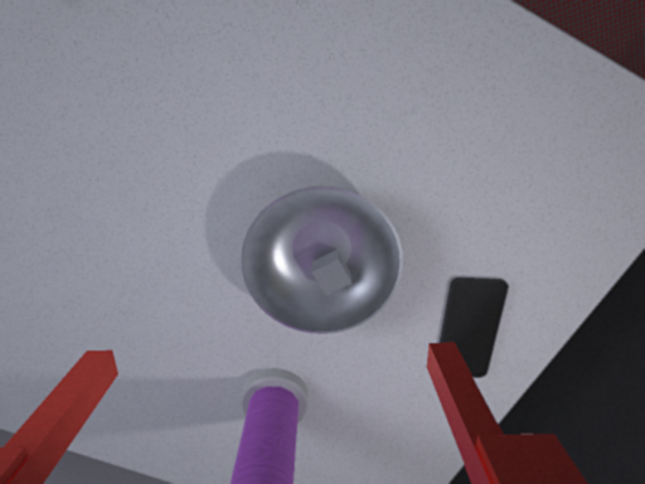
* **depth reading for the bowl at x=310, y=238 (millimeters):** 460
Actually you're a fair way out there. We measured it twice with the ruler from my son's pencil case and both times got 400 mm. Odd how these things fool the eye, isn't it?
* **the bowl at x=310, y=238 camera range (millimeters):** 400
